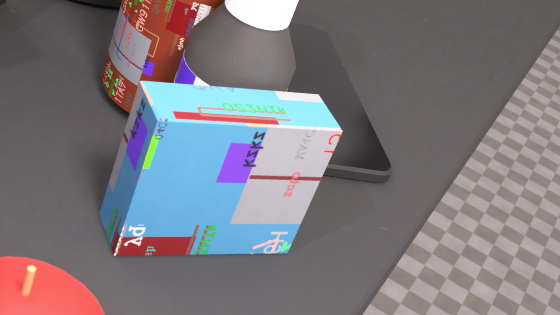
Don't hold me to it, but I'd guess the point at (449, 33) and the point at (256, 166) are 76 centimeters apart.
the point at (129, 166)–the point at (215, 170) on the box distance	3.5 centimeters
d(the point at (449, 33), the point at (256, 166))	35.9 centimeters
